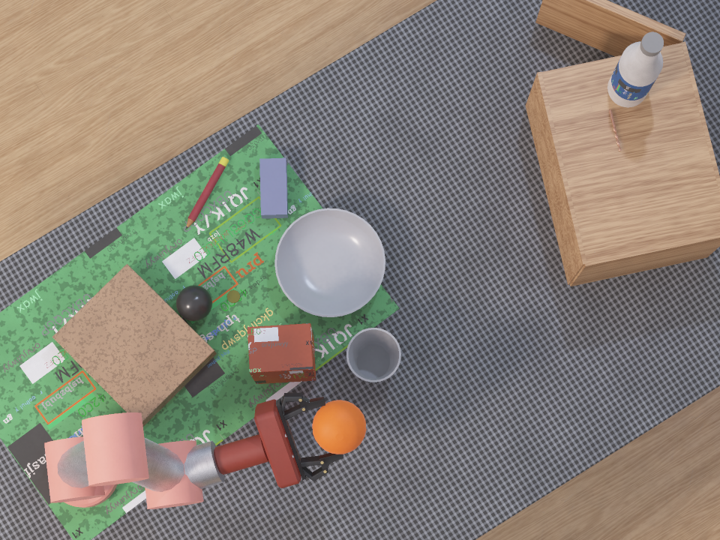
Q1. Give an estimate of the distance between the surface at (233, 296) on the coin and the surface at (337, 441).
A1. Close to 1.3 ft.

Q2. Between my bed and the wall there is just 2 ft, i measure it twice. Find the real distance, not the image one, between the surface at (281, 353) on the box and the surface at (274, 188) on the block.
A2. My estimate is 1 ft.

